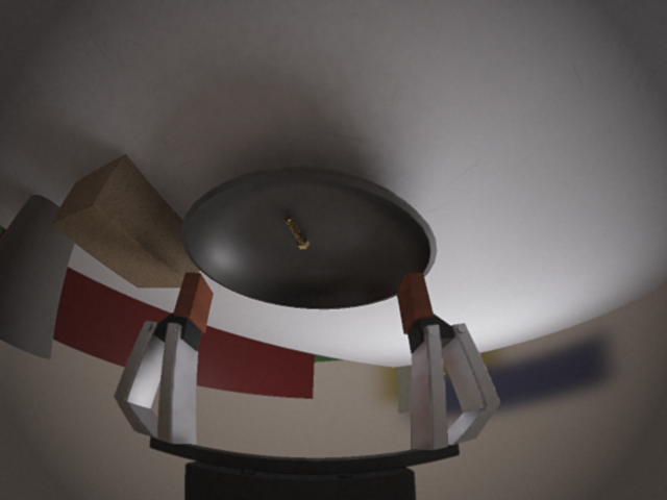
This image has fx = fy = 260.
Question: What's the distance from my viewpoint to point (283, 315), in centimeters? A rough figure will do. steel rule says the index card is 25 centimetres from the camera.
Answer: 30

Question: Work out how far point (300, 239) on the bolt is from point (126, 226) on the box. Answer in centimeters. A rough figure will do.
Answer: 9

